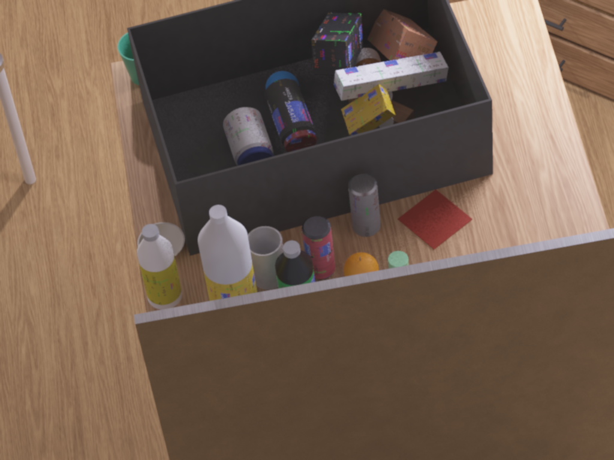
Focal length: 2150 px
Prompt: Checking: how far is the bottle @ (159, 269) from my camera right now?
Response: Roughly 3.88 m from the viewpoint.

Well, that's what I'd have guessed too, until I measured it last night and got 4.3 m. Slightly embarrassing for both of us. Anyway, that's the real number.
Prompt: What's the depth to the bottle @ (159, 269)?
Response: The answer is 4.3 m.

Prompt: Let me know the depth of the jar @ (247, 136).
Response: 4.56 m.

